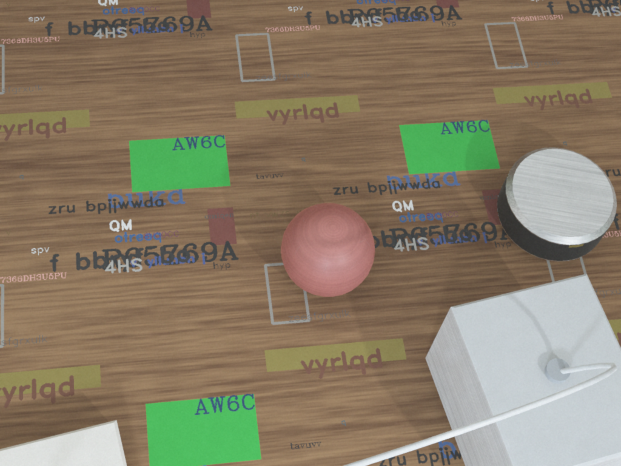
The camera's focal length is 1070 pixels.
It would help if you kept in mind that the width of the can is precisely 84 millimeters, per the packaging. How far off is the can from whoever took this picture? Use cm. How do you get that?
Actual size: about 8.4 cm (your figure)
Endpoints: (505, 179), (607, 230)
Apparent size = sqrt((607 - 505)^2 + (230 - 179)^2) = 114 px
Distance from the camera = focal length * actual size / apparent size = 1070 * 8.4 / 114 = 78.8 cm
